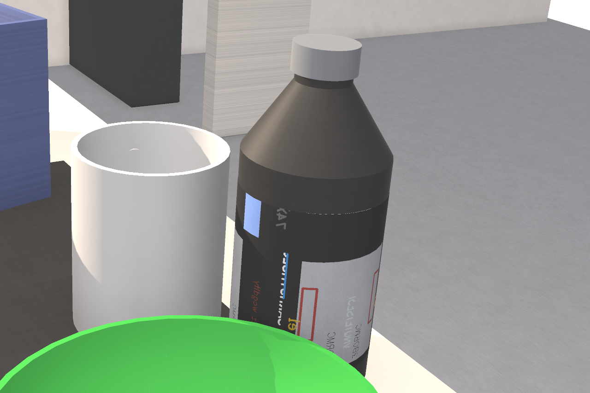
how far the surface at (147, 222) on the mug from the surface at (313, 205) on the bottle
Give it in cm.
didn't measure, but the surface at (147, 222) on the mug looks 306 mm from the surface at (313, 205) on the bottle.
8.6
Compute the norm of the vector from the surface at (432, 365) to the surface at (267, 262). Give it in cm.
168.6
